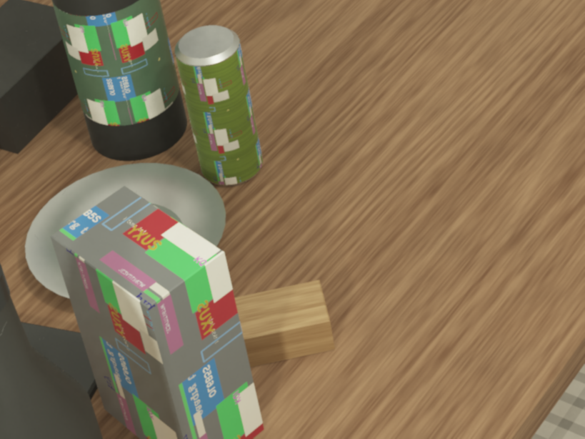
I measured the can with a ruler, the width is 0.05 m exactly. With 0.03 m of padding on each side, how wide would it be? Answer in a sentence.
That comes to 0.11 m.
